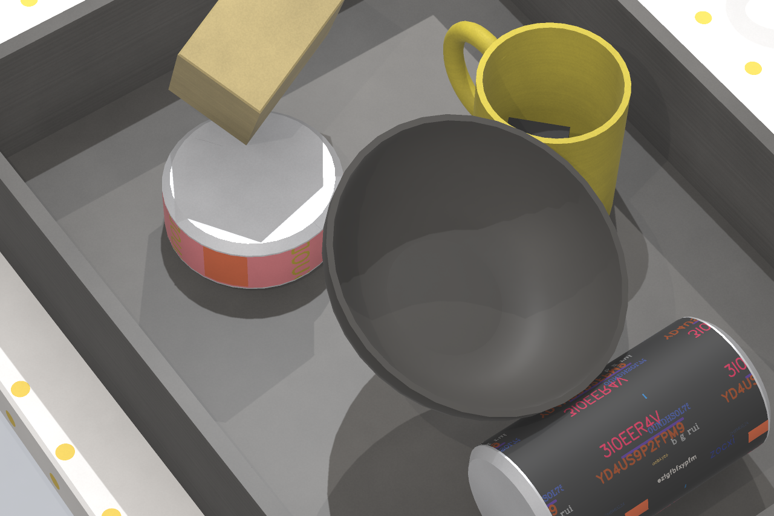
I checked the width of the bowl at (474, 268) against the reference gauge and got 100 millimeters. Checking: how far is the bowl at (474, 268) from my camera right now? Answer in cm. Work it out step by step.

Real size ≈ 10.0 cm (given)
Edges: (358, 154), (588, 384)
Apparent size = sqrt((588 - 358)^2 + (384 - 154)^2) = 325 px
Focal length ≈ 2480 px
Depth = focal length * real size / apparent size = 2480 * 10.0 / 325 = 76.3 cm
